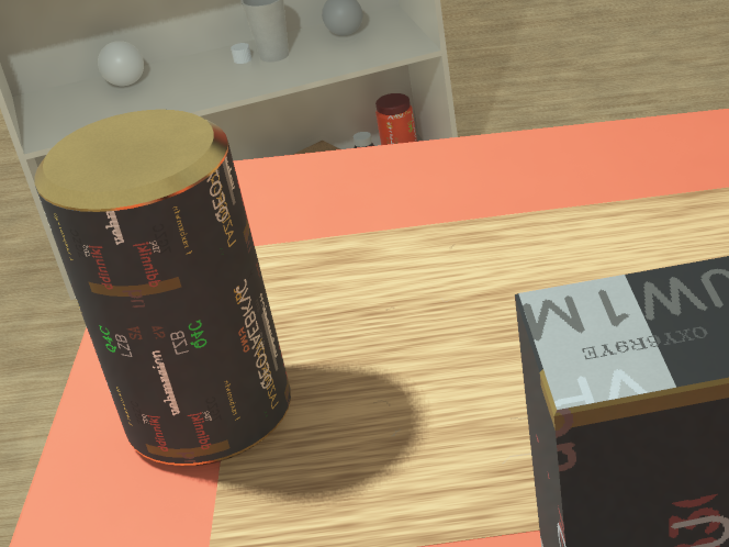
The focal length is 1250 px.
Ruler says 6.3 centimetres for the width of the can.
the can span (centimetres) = 13.2
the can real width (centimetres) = 6.3
